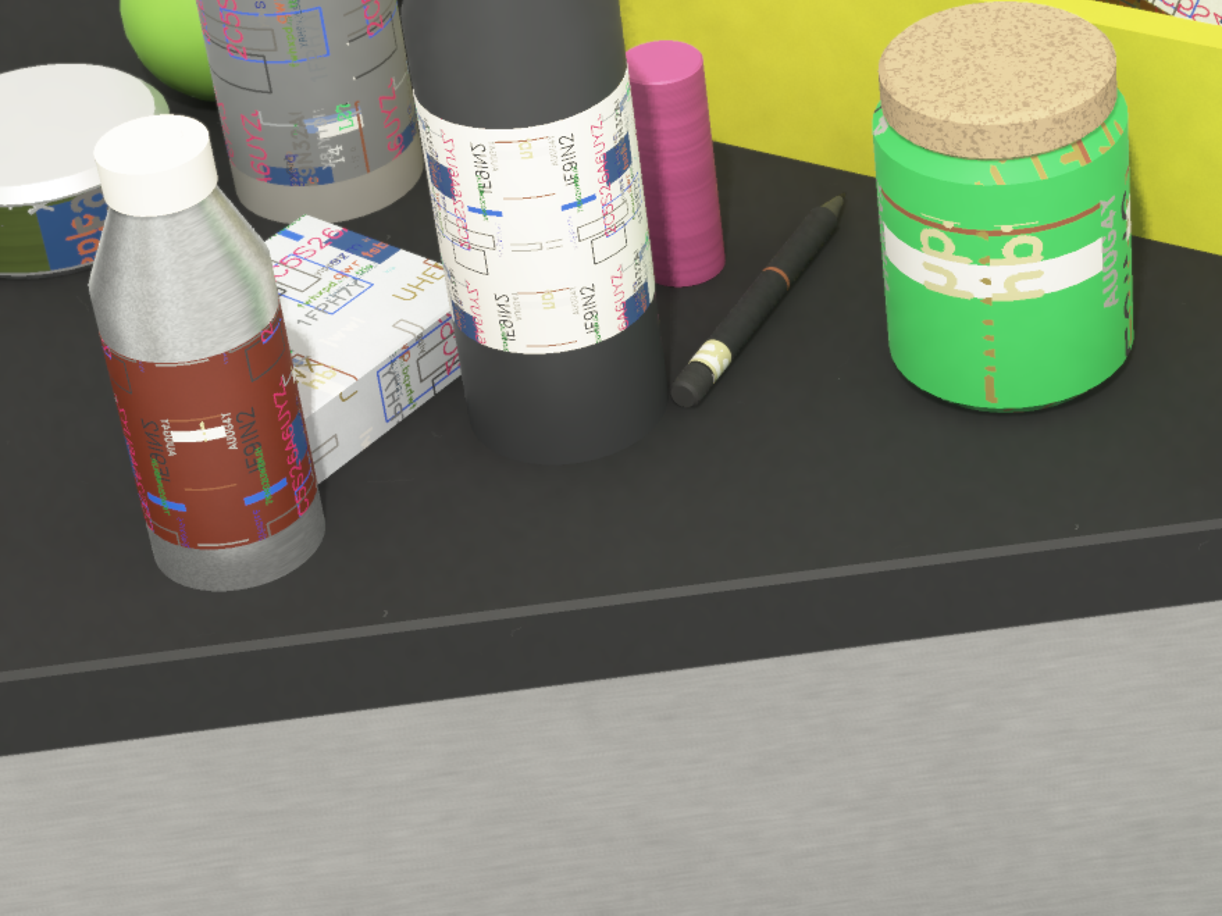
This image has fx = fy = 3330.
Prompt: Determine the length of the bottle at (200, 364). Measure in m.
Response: 0.138

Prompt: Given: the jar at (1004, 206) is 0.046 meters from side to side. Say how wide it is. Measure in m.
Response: 0.046

